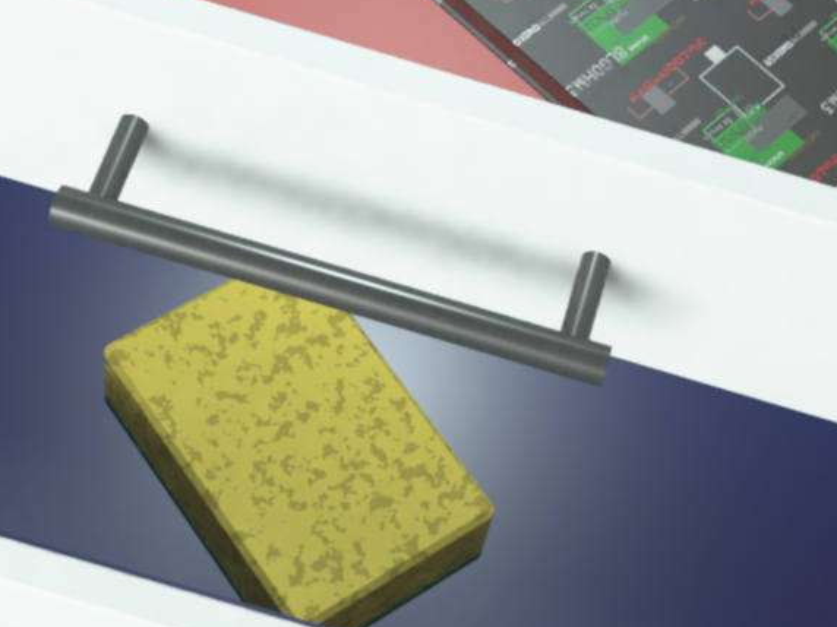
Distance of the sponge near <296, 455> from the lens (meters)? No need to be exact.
0.72 m
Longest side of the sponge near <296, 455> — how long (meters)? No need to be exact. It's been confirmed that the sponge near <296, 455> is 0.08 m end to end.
0.08 m
